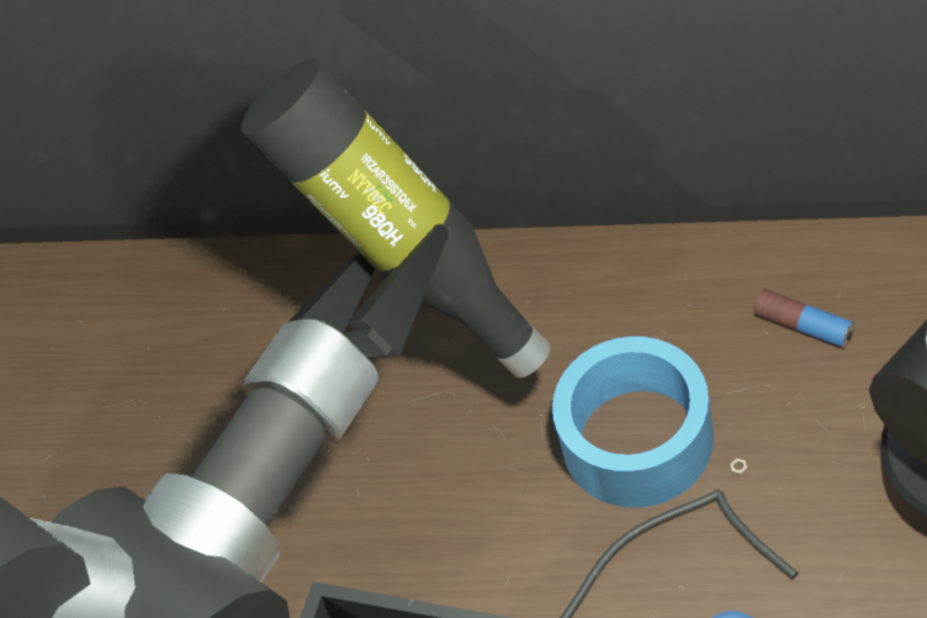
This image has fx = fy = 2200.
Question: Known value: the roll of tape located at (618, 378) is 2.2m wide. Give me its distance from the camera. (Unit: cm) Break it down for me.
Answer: 2.2m can't be right, so I'll go by the picture.
True size ≈ 9.7 cm
Edge pixels: (560, 442), (708, 401)
Size in the image = √((708 - 560)² + (442 - 401)²) = 154 px
Depth = focal length × true size / size in the image = 2200 × 9.7 / 154 = 138.6 cm
